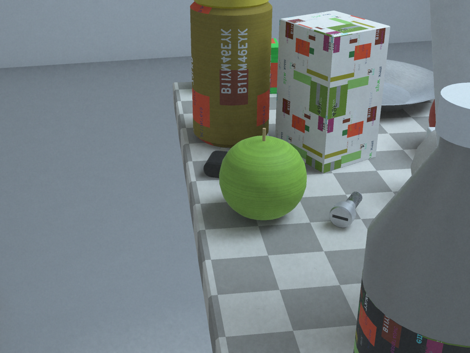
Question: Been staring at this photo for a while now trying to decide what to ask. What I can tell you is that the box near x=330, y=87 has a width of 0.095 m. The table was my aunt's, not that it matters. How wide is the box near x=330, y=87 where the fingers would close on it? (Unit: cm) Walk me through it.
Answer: Physical span = 9.5 cm (from the question)
There's nothing to calculate: the width is 9.5 cm.
